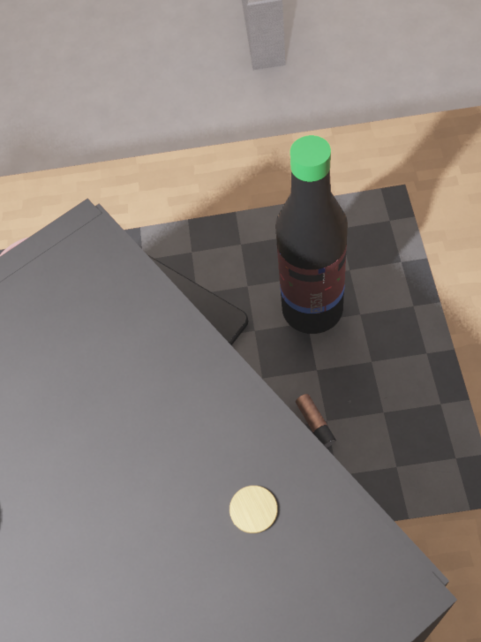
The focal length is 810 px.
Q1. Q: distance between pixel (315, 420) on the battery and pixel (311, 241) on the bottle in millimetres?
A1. Close to 169 millimetres.

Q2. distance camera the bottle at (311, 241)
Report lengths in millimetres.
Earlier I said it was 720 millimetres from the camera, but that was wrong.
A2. 657 millimetres.

